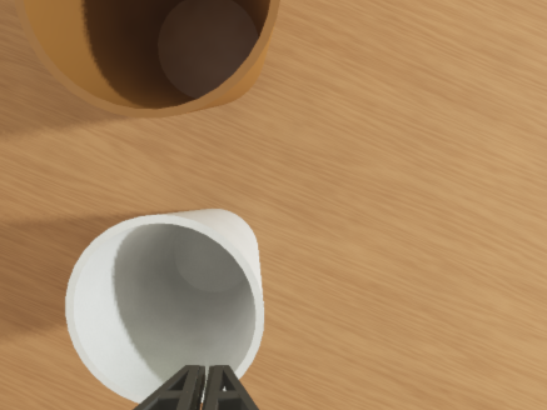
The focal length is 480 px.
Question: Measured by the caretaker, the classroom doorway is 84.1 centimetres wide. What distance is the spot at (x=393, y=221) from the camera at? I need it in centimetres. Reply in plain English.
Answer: The camera is separated from the spot at (x=393, y=221) by 27.2 cm.

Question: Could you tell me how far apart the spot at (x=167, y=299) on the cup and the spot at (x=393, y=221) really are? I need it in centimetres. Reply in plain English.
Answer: Straight-line distance, the spot at (x=167, y=299) on the cup to the spot at (x=393, y=221): 13.2 cm.

